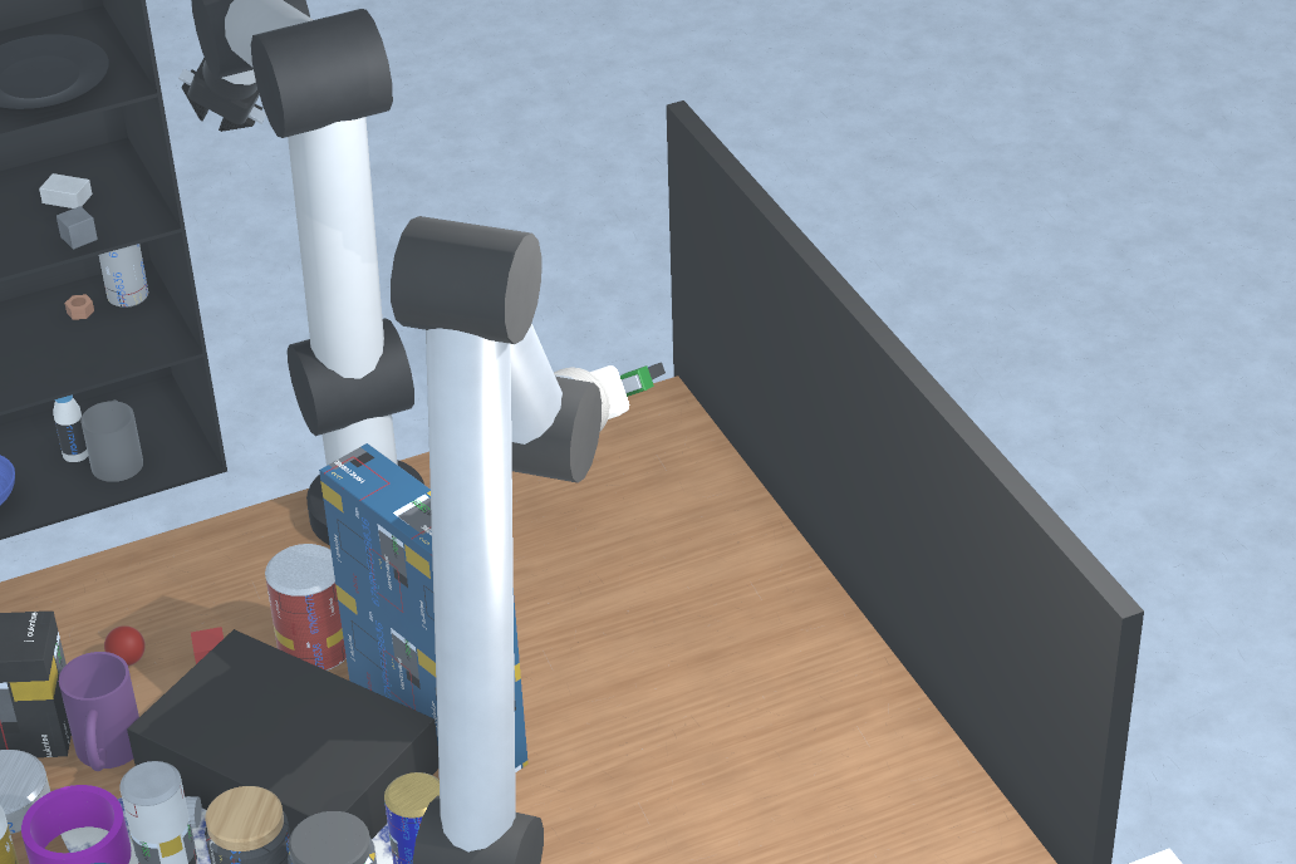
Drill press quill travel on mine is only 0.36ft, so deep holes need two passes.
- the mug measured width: 0.2ft
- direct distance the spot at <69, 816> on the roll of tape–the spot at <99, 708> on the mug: 0.3ft
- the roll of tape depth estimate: 8ft
